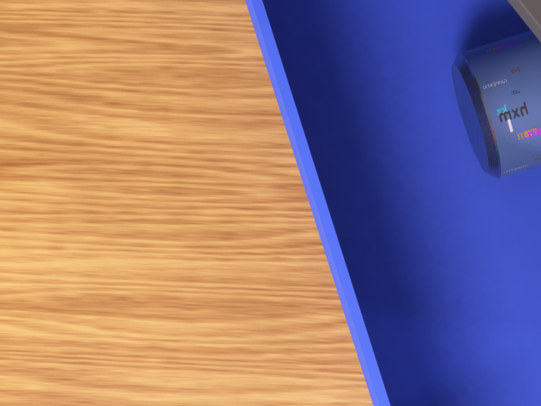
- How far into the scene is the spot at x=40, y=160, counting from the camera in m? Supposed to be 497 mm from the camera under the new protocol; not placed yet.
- 0.853 m.
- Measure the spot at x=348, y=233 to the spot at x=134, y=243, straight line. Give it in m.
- 0.112 m.
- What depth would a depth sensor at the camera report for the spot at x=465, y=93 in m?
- 0.802 m.
